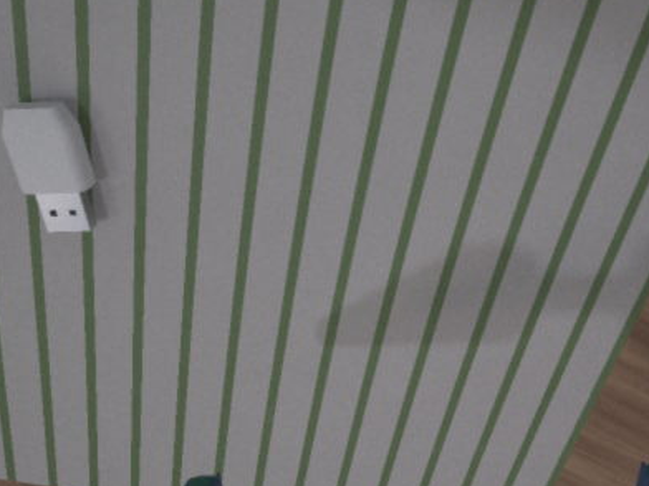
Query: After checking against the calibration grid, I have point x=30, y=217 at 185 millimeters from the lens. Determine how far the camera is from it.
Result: 185 millimeters
